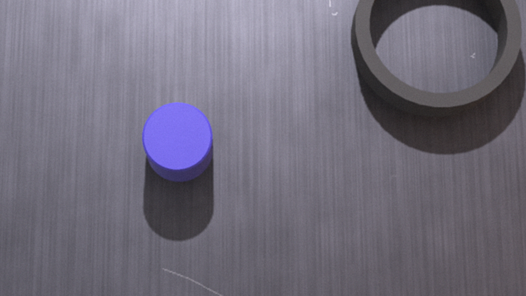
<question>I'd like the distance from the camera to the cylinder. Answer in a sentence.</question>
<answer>The depth at the cylinder is 60.9 centimeters.</answer>
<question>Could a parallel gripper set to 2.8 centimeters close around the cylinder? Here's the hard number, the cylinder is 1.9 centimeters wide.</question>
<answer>yes</answer>
